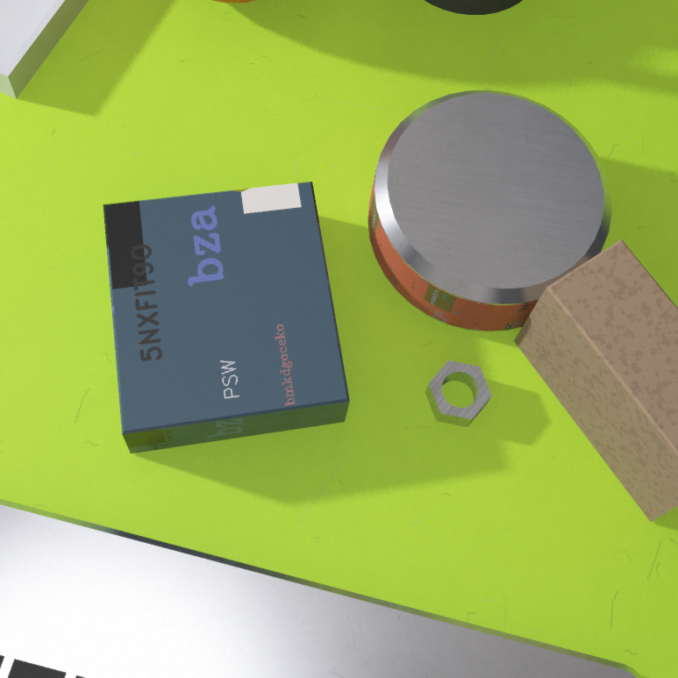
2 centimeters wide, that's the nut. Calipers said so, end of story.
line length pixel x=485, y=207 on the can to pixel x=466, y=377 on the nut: 6 centimeters.
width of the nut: 2 centimeters.
